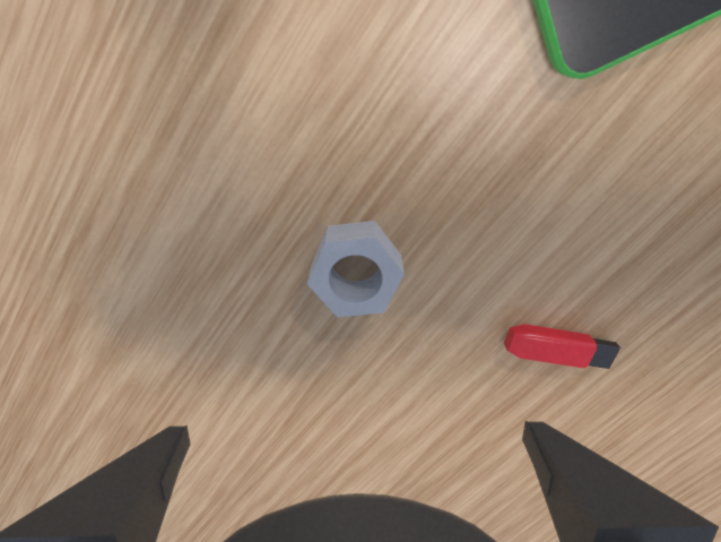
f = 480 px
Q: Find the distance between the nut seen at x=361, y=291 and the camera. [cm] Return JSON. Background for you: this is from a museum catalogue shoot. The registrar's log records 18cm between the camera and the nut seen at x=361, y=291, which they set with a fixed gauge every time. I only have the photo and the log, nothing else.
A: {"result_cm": 18}
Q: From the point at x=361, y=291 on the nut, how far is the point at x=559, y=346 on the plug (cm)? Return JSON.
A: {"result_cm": 8.3}
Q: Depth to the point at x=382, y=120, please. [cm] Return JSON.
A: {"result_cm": 15.9}
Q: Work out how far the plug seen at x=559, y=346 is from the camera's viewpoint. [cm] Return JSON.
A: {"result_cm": 19}
